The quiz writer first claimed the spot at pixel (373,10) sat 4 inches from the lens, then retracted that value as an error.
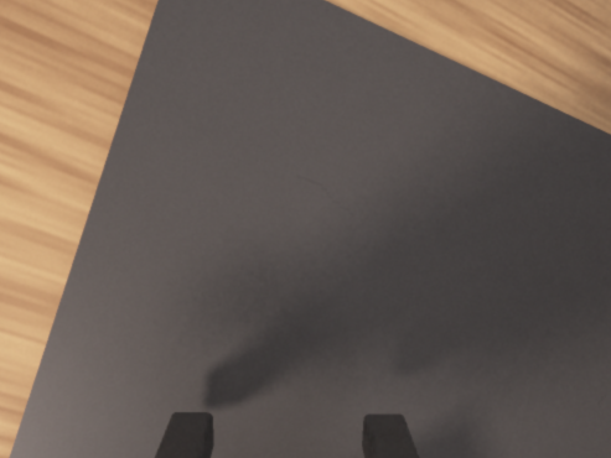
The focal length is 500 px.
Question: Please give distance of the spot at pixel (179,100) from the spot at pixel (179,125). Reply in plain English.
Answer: I'd say 0.2 inches.

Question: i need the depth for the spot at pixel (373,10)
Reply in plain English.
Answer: About 5.2 inches.

